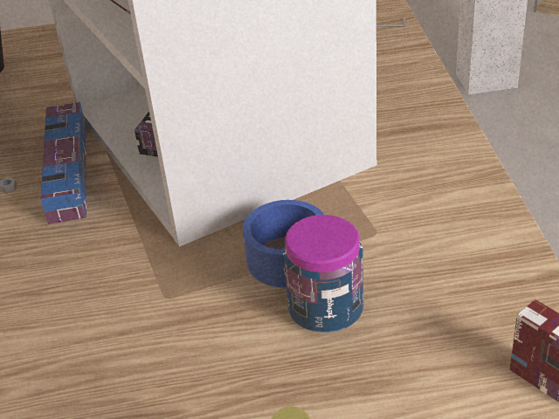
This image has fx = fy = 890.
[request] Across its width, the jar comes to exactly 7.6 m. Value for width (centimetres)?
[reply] About 7.6cm, going by the photo. Is 7.6 m a typo?
